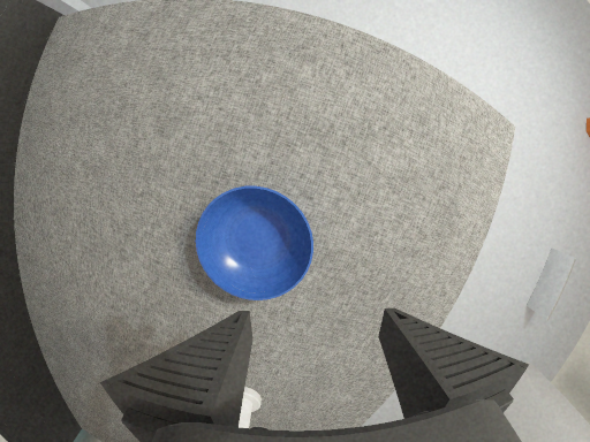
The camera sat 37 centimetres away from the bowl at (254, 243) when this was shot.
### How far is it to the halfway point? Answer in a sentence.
That would be 18.5 centimetres.

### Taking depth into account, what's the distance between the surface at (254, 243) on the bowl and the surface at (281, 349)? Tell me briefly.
22.1 centimetres

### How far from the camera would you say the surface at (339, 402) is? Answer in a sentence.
The depth is 45.8 centimetres.

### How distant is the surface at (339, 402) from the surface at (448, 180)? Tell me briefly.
Straight line: 53.8 centimetres.

